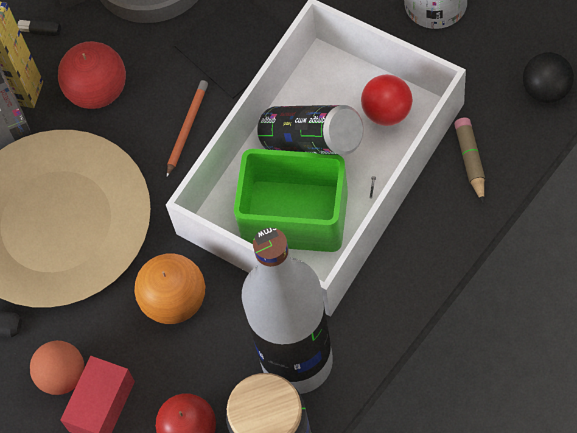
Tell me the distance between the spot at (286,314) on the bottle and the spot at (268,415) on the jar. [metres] ~0.12 m.
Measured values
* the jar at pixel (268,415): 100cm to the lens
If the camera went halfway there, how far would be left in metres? 0.5 m.
